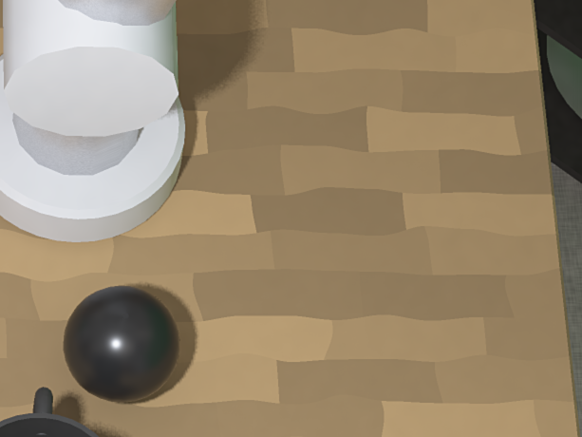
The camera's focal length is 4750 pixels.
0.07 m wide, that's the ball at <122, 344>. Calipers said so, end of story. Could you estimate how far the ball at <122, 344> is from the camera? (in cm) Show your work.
Physical size = 7.0 cm (from the question)
Edges: (80, 303), (163, 385)
Apparent size = sqrt((163 - 80)^2 + (385 - 303)^2) = 117 px
Depth = focal length * physical size / apparent size = 4750 * 7.0 / 117 = 284.2 cm
